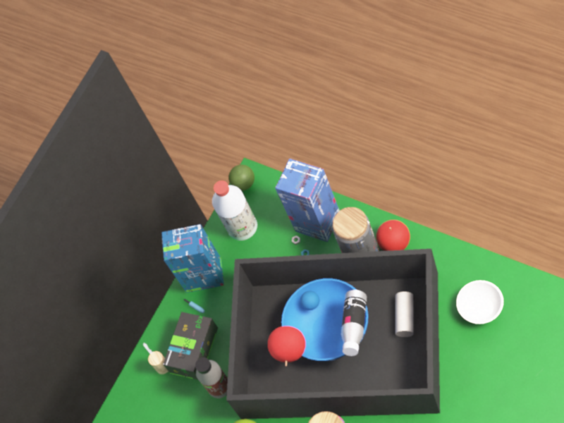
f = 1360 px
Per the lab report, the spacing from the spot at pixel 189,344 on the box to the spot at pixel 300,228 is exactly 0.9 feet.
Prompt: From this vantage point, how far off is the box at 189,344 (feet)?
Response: 7.3 feet

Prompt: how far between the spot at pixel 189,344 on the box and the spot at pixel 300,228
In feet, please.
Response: 0.9 feet

